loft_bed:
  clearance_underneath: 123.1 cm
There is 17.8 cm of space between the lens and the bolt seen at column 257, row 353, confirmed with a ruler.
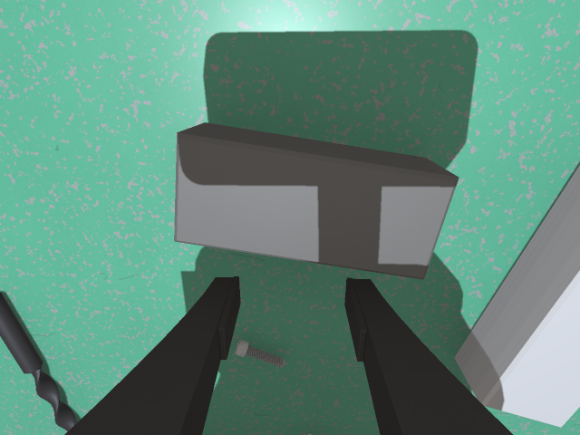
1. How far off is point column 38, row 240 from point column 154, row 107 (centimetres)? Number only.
9.2
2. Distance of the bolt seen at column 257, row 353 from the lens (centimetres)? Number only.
17.8
